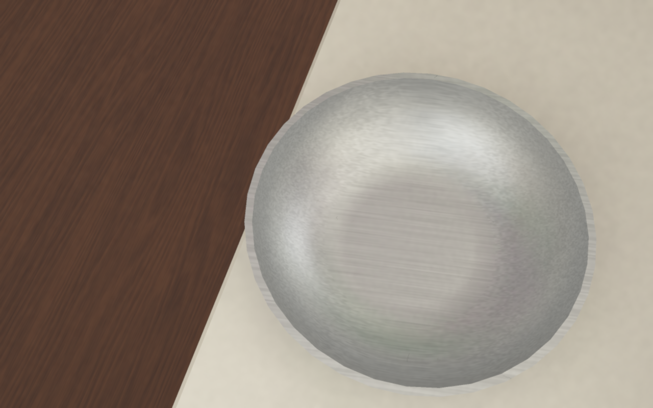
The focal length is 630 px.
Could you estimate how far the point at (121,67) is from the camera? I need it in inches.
That's 44.8 in.
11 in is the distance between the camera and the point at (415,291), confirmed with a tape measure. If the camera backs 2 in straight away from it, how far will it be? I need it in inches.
It works out to 13 in.
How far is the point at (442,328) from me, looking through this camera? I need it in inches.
The camera is 10.7 in from the point at (442,328).
